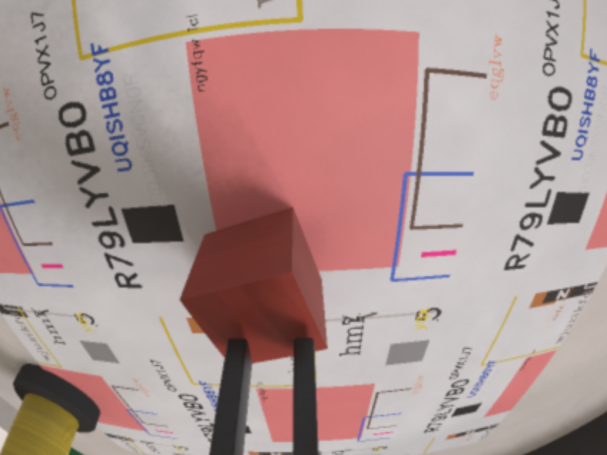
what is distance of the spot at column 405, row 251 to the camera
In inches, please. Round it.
~6 in

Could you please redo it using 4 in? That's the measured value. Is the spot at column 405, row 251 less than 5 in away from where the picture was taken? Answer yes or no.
yes

